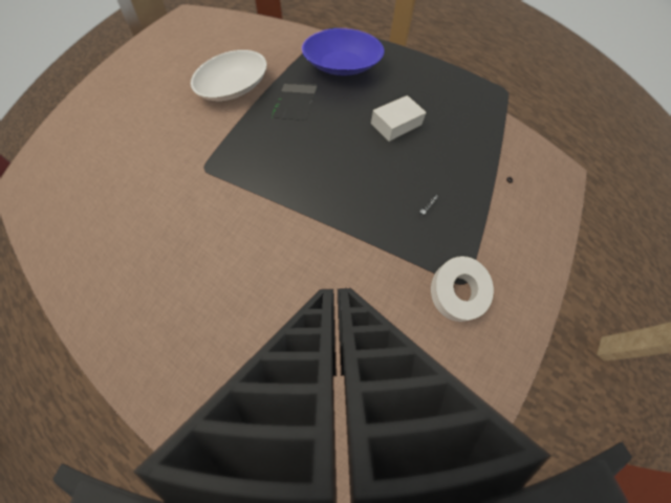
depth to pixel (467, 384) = 298 mm
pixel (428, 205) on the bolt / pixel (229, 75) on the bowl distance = 400 mm
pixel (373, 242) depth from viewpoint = 351 mm
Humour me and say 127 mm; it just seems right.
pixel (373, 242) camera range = 351 mm
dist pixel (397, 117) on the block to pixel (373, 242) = 181 mm
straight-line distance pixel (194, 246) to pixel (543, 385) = 1537 mm
